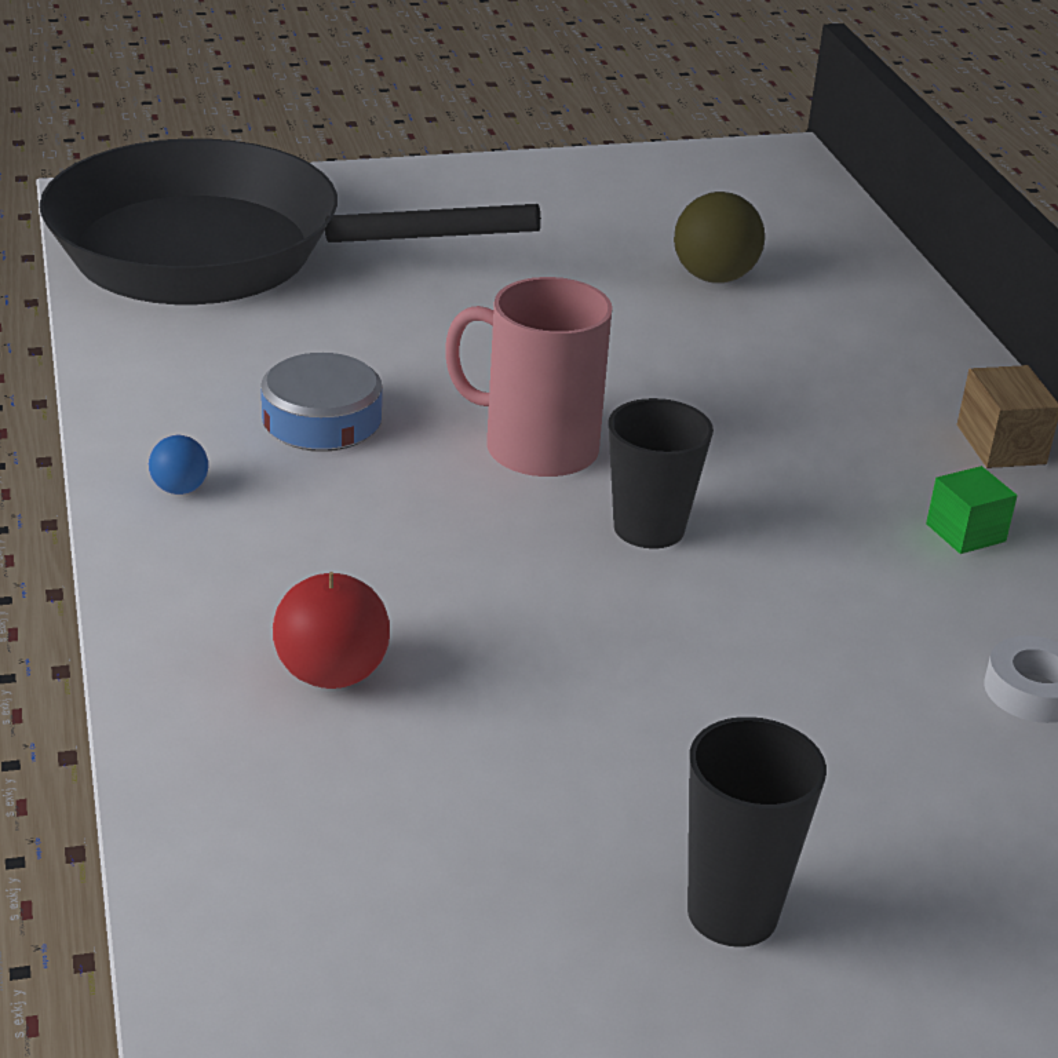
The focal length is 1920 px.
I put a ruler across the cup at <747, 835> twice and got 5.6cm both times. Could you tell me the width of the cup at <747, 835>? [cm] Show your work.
Actual size ≈ 5.6 cm (given)
No estimate is needed, so the answer is 5.6 cm.
